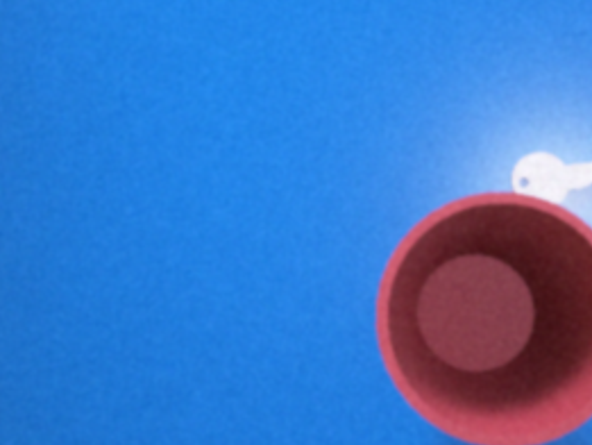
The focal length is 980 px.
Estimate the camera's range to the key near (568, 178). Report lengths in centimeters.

35 centimetres

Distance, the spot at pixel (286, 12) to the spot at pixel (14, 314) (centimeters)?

15 centimetres

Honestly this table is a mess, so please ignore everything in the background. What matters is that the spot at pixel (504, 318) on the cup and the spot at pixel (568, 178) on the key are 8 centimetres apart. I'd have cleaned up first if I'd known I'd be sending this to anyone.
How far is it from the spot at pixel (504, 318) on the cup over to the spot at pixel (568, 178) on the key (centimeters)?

8 centimetres

